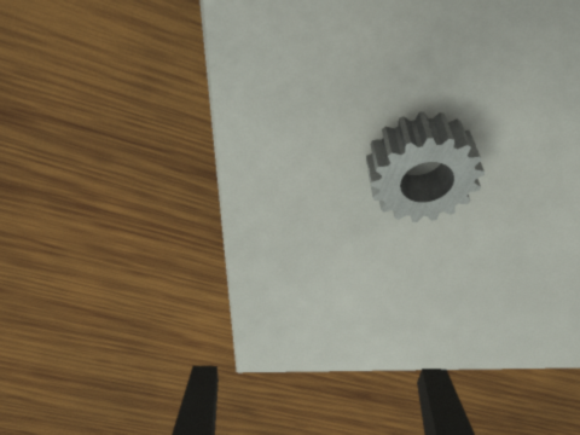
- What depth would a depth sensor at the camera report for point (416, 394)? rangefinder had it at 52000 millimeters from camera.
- About 345 millimeters, going by the photo. Is 52000 millimeters a typo?
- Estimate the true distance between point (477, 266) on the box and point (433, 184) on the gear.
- 44 millimeters.
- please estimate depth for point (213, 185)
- 233 millimeters.
